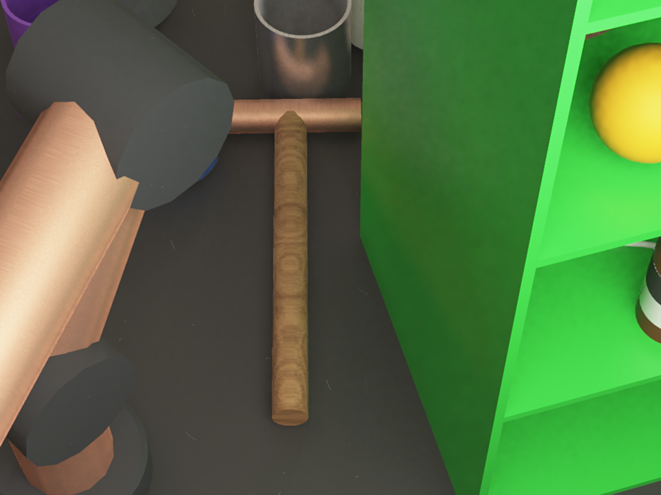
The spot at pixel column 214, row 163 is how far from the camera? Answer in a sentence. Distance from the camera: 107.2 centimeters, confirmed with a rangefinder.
The distance from the camera to the spot at pixel column 214, row 163 is 107.2 centimeters.
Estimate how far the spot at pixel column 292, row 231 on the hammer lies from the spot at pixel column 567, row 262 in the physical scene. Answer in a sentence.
Taking depth into account, the spot at pixel column 292, row 231 on the hammer and the spot at pixel column 567, row 262 are 25.1 centimeters apart.
